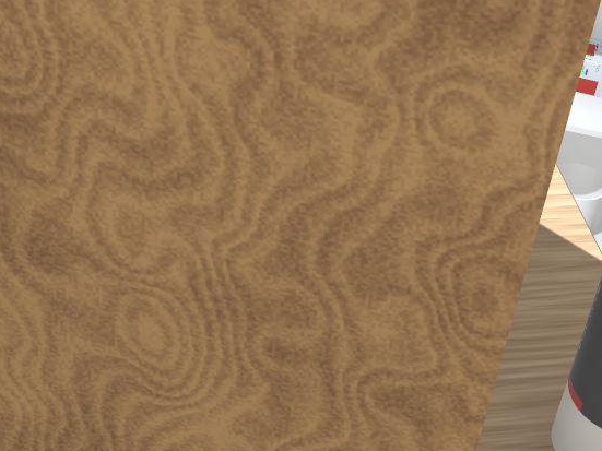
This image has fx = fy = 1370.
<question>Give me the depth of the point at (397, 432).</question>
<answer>466 mm</answer>
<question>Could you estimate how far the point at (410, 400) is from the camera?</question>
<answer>454 mm</answer>
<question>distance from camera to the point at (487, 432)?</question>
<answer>718 mm</answer>
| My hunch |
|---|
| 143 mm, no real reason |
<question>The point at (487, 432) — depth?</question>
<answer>718 mm</answer>
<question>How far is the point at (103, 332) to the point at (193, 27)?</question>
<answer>135 mm</answer>
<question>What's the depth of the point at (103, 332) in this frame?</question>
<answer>474 mm</answer>
